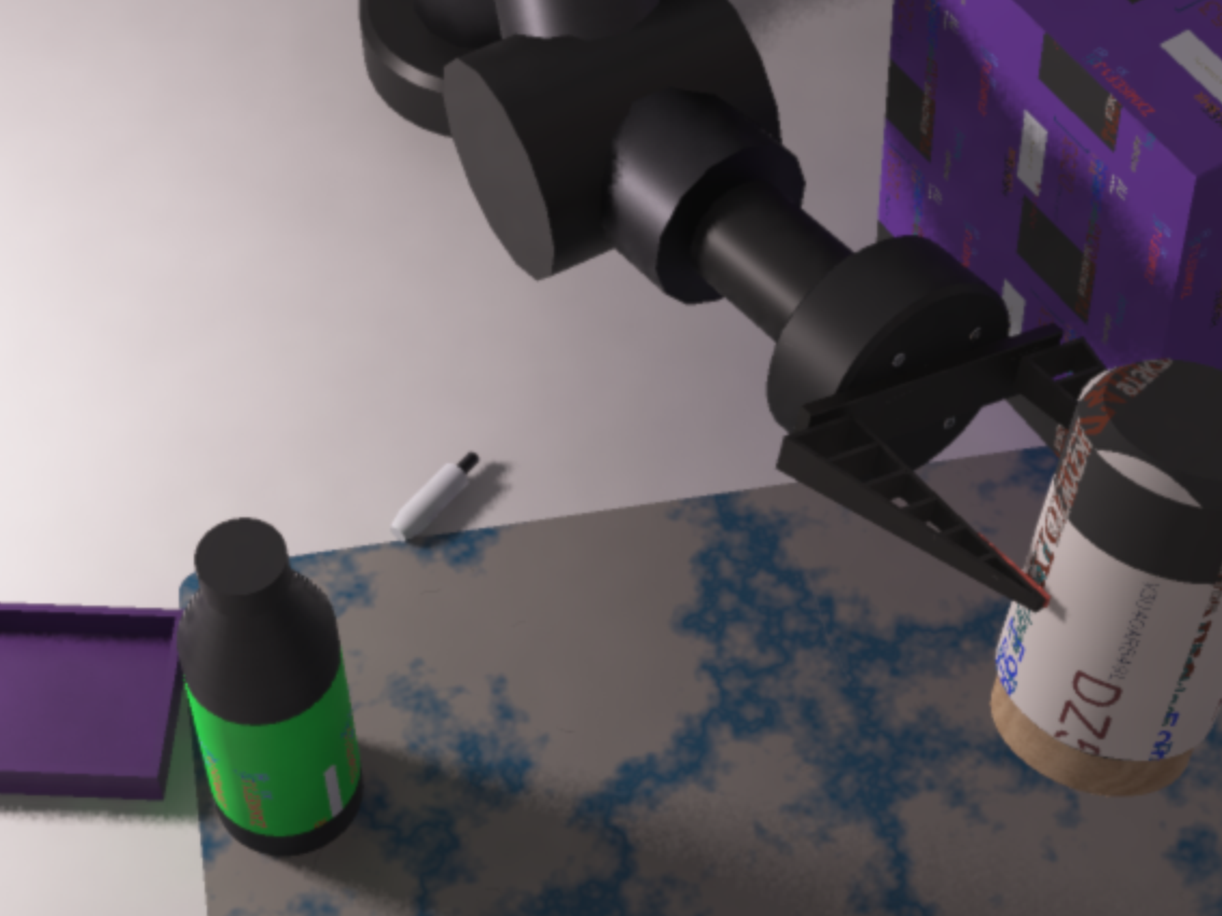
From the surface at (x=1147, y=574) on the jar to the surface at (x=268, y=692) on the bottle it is 291 mm.
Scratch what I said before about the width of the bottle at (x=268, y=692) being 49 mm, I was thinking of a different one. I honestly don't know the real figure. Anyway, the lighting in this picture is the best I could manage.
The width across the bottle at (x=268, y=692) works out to 51 mm.
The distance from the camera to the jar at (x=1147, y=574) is 894 mm.
